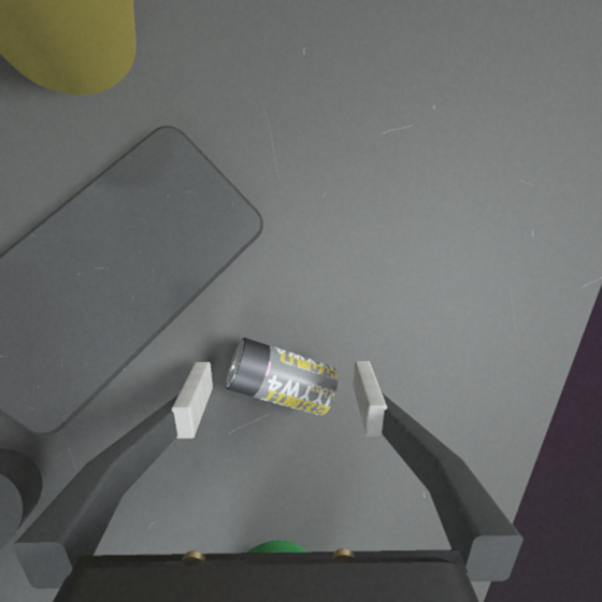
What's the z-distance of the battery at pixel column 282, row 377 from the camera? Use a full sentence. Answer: In camera coordinates, the battery at pixel column 282, row 377 has a depth of 15.6 cm.
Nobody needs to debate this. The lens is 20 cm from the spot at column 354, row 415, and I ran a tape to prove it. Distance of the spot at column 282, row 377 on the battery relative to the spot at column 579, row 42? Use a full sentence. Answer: The straight-line distance between the spot at column 282, row 377 on the battery and the spot at column 579, row 42 is 33.6 cm.
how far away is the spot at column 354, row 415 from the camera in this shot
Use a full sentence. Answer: The depth of the spot at column 354, row 415 is 20 cm.
